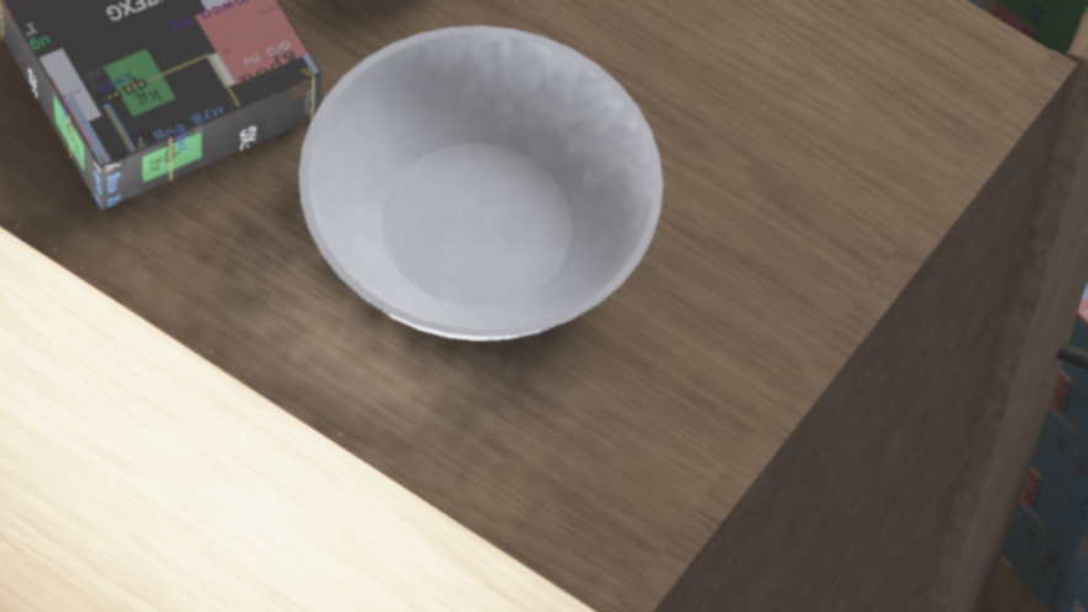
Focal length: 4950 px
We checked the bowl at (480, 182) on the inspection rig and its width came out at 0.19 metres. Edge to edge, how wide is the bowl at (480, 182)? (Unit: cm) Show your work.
True size ~ 19.0 cm (as stated)
There's nothing to calculate: the width is 19.0 cm.
